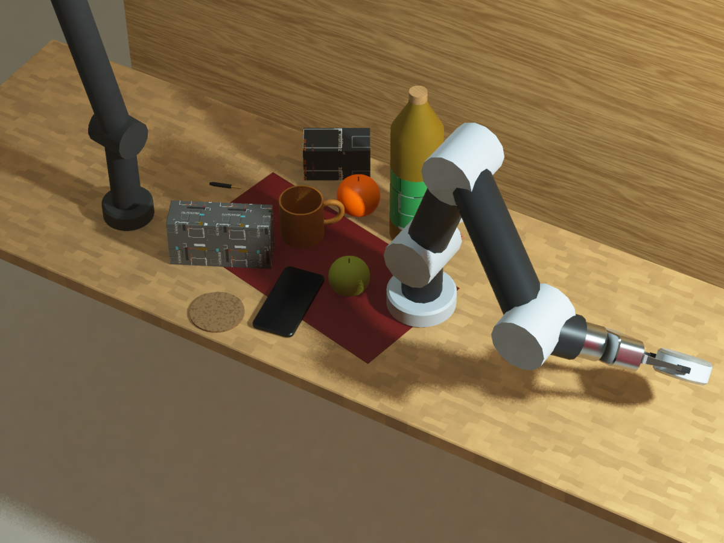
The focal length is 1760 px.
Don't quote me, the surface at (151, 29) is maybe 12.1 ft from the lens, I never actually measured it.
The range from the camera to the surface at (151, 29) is 12 ft.
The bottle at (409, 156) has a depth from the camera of 9.4 ft.
